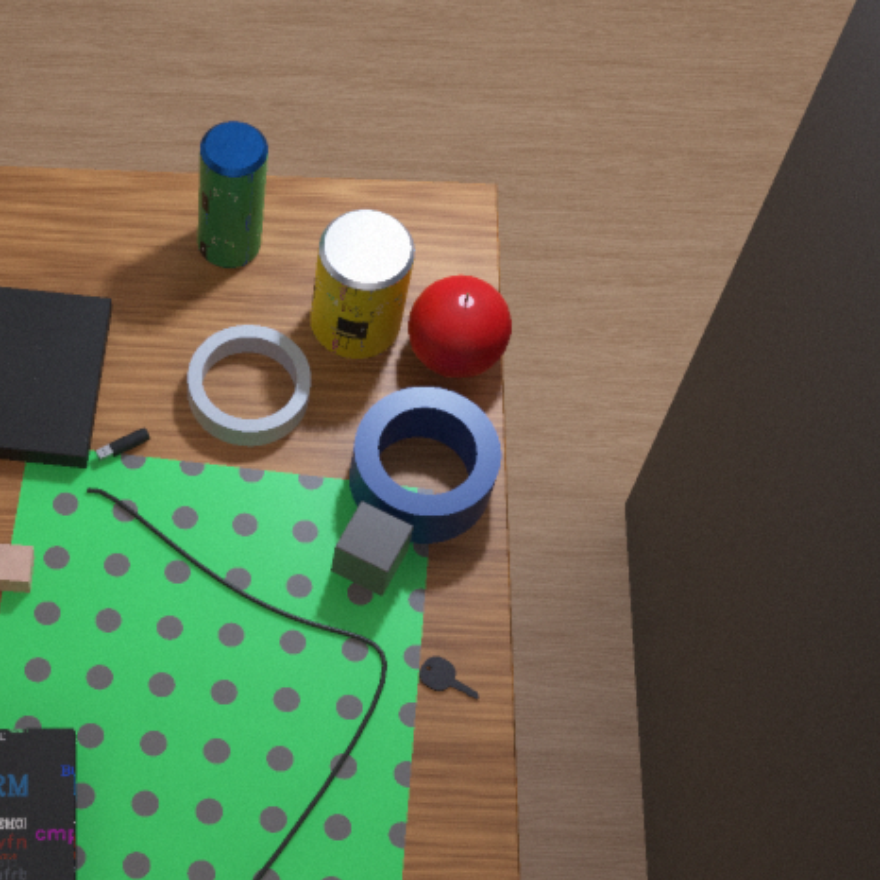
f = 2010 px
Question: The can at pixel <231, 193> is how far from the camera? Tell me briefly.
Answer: Roughly 1.56m.

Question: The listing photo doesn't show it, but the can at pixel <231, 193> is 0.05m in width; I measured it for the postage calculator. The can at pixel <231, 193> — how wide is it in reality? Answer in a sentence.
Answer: You said it's 0.05m.

